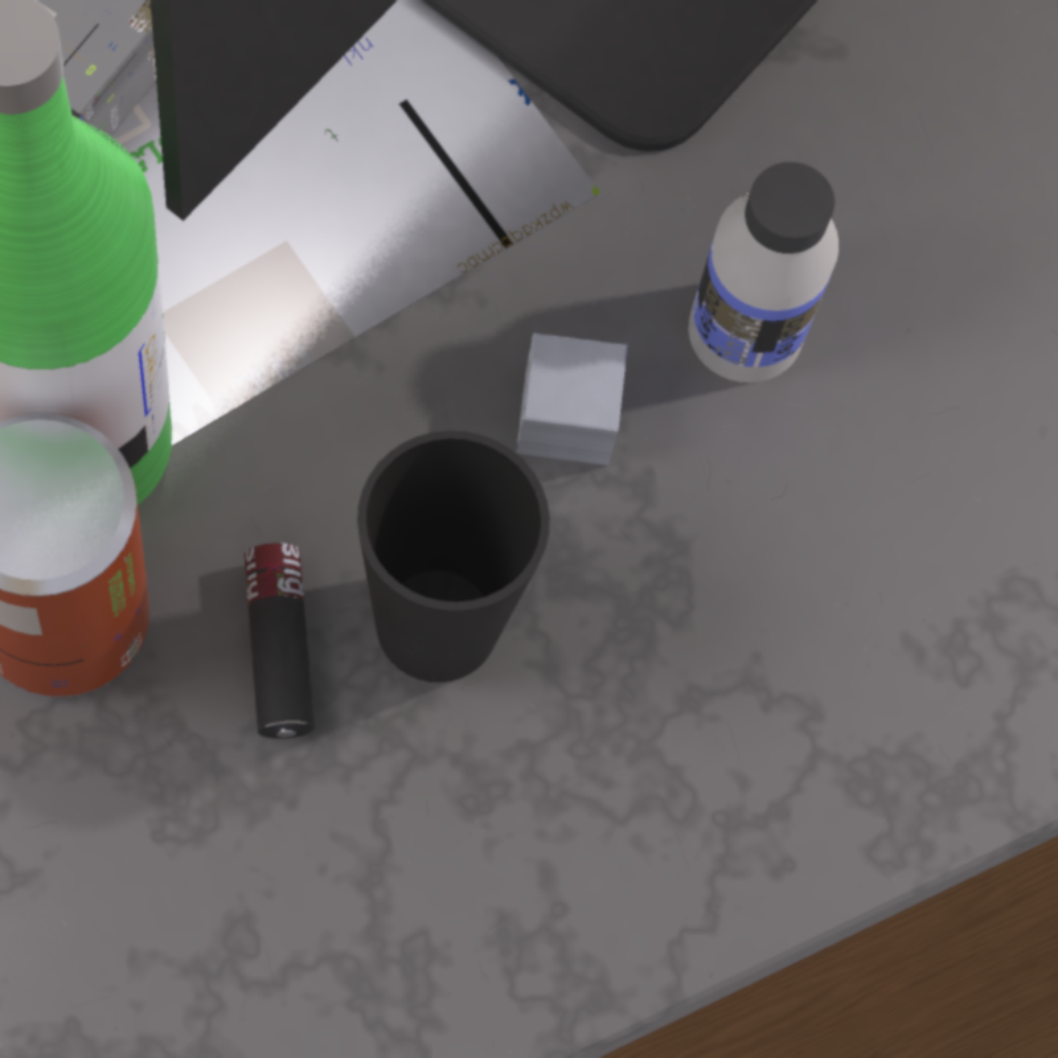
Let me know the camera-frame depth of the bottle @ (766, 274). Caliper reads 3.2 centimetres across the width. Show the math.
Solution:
True size = 3.2 cm, as given
Edges: (711, 250), (823, 293)
Size in the image = √((823 − 711)² + (293 − 250)²) = 120 px
Focal length ≈ 2990 px
Depth = focal length × true size ÷ size in the image = 2990 × 3.2 ÷ 120 = 79.7 cm
